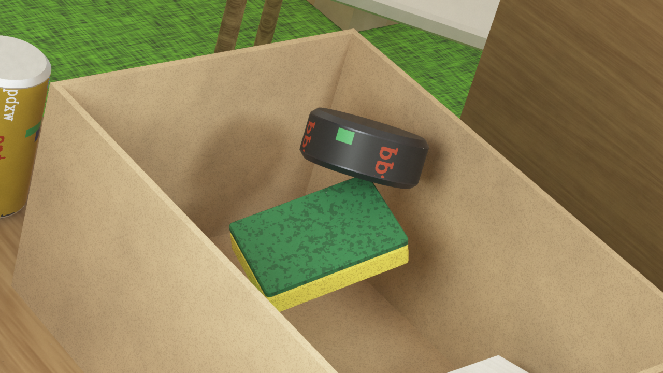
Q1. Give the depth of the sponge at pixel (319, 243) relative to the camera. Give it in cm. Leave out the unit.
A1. 123.2

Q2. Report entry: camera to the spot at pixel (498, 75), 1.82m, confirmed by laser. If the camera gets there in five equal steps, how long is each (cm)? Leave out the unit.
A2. 36.4

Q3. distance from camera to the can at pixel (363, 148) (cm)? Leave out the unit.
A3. 122.5

